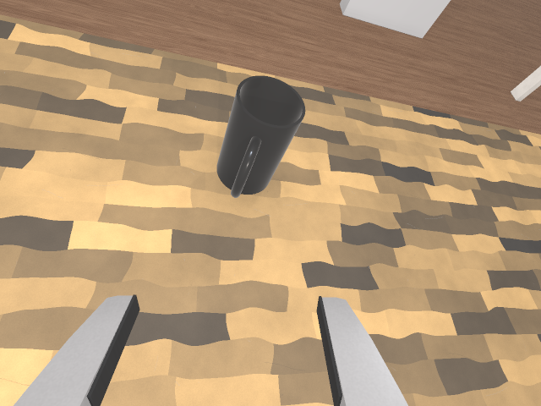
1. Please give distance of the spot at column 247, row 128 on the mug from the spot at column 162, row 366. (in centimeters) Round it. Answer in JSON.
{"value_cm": 21}
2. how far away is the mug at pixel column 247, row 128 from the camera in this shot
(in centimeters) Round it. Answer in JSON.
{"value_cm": 29}
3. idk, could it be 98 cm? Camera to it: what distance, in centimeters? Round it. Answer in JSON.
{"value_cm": 29}
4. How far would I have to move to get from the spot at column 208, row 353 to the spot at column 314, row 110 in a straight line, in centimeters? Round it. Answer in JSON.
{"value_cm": 36}
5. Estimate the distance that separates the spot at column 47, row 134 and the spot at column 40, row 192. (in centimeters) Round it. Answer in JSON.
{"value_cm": 7}
